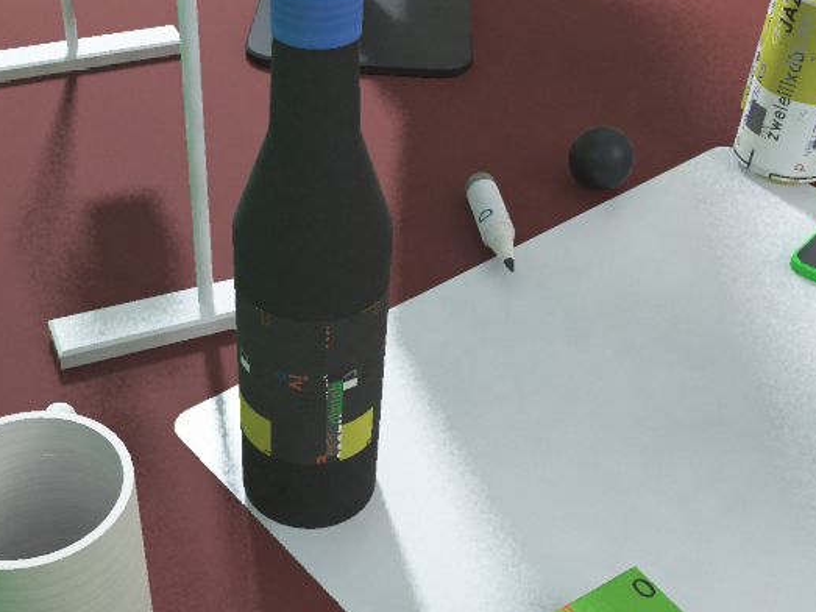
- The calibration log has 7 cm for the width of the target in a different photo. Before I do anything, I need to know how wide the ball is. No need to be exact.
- Just about 4 cm.
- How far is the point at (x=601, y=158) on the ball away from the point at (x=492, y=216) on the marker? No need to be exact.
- I'd say 9 cm.
